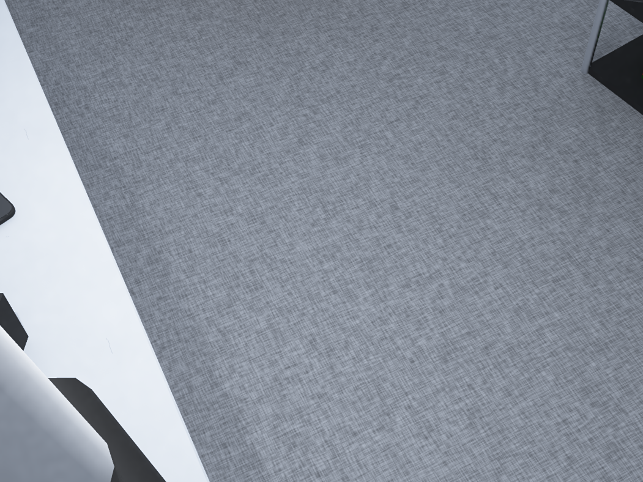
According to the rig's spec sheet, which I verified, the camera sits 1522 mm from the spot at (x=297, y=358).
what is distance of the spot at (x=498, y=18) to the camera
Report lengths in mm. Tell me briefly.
The camera is 2058 mm from the spot at (x=498, y=18).
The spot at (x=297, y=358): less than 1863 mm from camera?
yes
